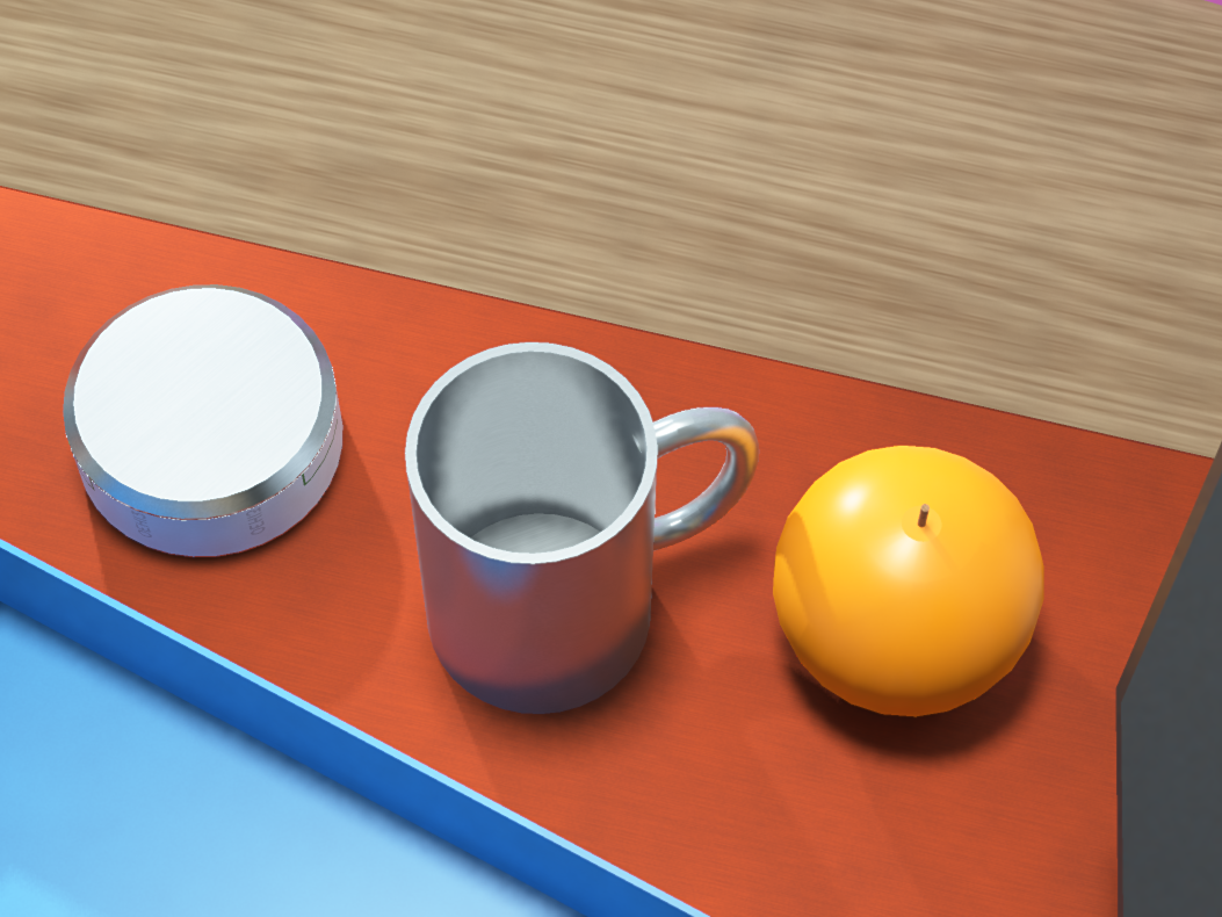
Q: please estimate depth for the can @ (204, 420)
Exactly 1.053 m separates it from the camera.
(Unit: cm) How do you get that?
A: Depth ≈ 105.3 cm (given)
So the depth is 105.3 cm.
